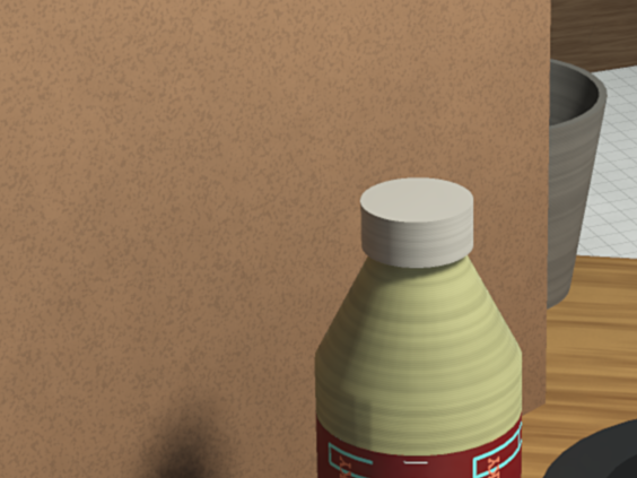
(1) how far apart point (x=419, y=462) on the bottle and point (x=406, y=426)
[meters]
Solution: 0.011
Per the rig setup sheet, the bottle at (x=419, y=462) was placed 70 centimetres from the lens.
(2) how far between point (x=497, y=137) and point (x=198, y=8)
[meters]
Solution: 0.148
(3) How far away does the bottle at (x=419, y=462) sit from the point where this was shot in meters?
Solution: 0.7
